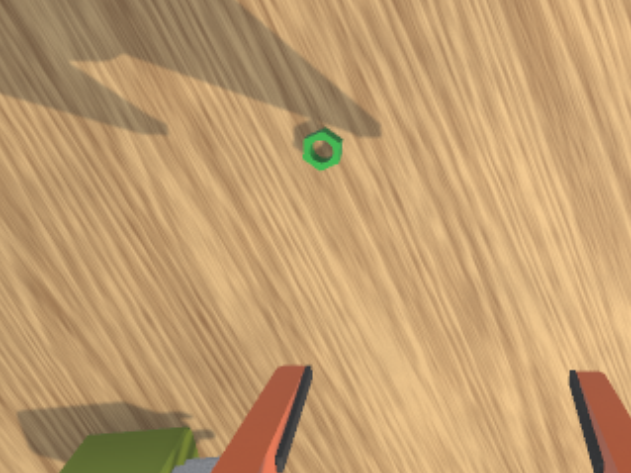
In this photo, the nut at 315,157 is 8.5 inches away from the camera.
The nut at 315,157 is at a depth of 8.5 inches.
